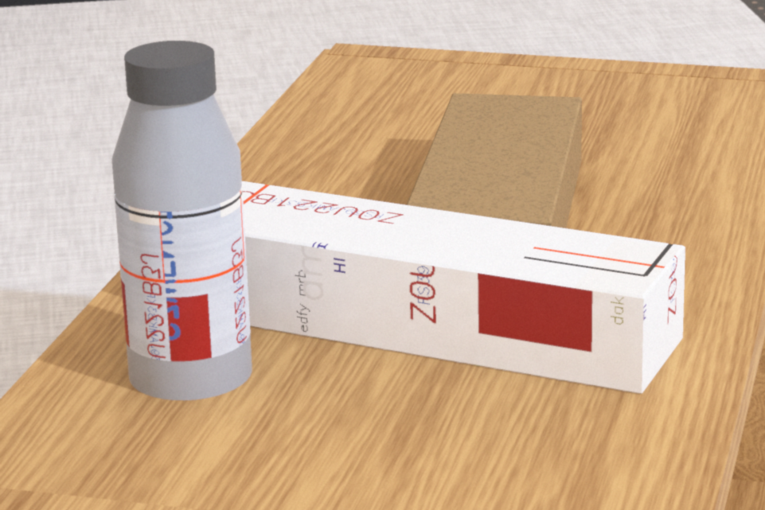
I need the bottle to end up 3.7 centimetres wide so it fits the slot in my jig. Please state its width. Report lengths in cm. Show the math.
Depth ≈ 73.8 cm
Edges: (116, 224), (242, 216)
Apparent size = sqrt((242 - 116)^2 + (224 - 216)^2) = 126 px
Focal length ≈ 2170 px
True size = depth * apparent size / focal length = 73.8 * 126 / 2170 = 4.3 cm
